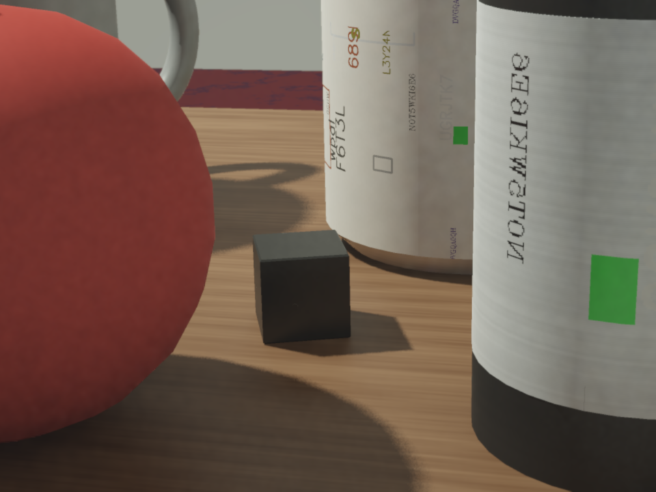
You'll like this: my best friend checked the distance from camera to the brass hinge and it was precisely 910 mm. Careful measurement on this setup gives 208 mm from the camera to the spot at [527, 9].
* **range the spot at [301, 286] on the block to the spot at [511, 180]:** 89 mm.
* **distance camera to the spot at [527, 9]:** 208 mm.
